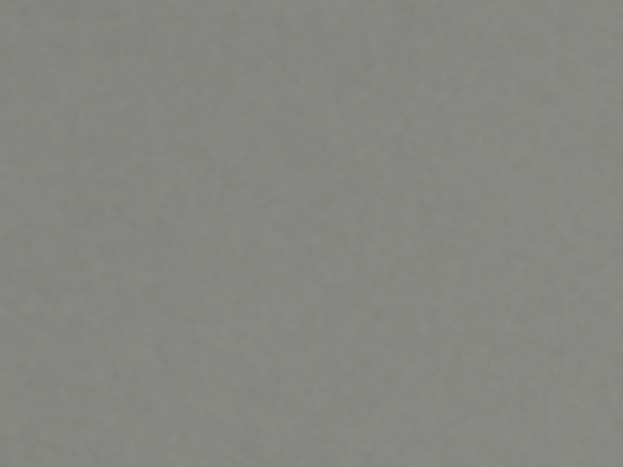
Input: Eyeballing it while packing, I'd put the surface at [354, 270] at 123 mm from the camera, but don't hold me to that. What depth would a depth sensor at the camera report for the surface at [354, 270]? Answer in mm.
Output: The depth of the surface at [354, 270] is 169 mm.
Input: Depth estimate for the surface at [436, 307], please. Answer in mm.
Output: Along the camera's viewing axis, the surface at [436, 307] is 169 mm out.
